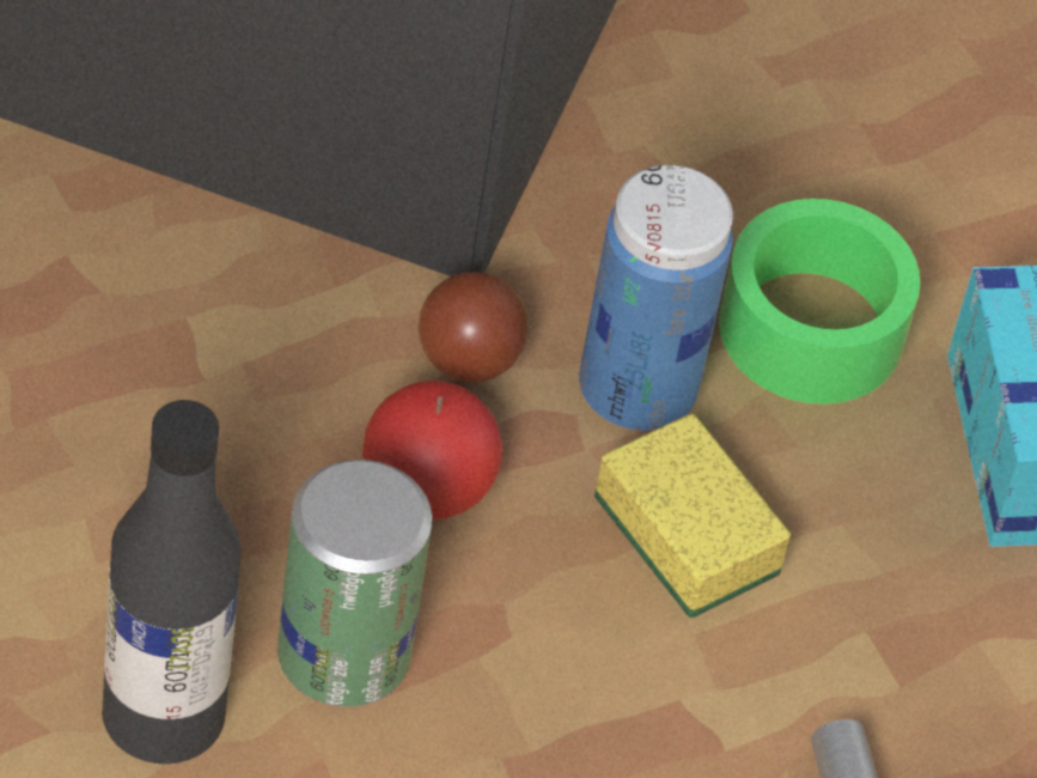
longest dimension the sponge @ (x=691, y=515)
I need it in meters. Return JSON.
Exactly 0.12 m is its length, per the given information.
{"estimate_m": 0.12}
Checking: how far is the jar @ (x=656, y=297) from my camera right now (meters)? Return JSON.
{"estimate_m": 2.8}
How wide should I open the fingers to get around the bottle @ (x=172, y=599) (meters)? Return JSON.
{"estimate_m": 0.08}
